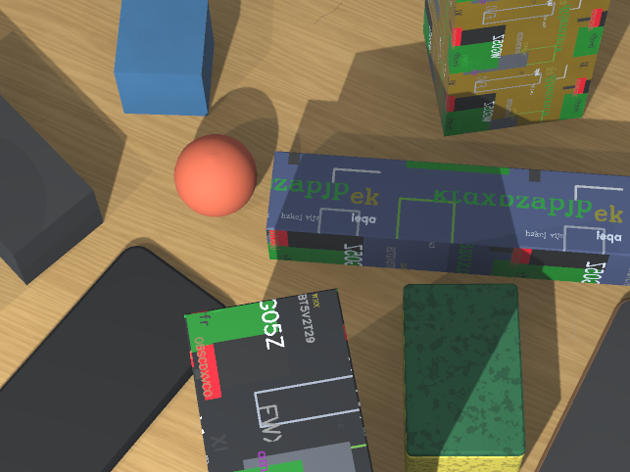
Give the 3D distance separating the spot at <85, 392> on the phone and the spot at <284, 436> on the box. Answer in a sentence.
My estimate is 19.8 cm.
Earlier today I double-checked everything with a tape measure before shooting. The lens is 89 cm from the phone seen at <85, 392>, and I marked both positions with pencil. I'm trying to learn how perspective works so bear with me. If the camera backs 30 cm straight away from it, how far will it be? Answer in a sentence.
It works out to 119 cm.
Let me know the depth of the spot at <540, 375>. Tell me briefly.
89.7 cm.
